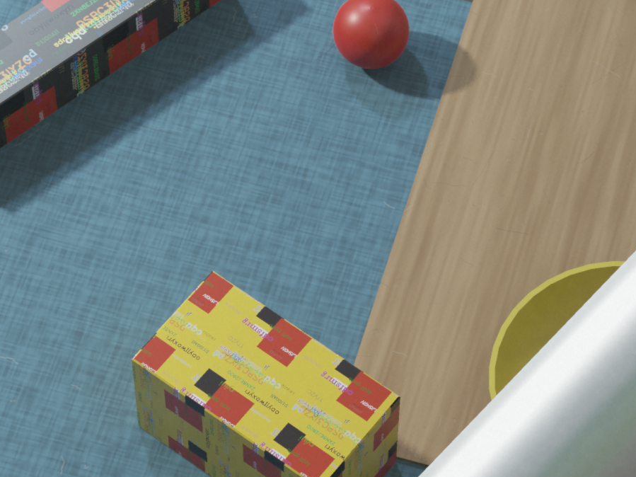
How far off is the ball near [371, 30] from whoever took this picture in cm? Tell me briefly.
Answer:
Approximately 157.9 centimetres.
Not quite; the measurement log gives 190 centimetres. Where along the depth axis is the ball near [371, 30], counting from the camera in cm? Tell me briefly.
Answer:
190 centimetres, going by the figure you gave.
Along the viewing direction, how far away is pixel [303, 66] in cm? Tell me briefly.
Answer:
That's 194.2 centimetres.
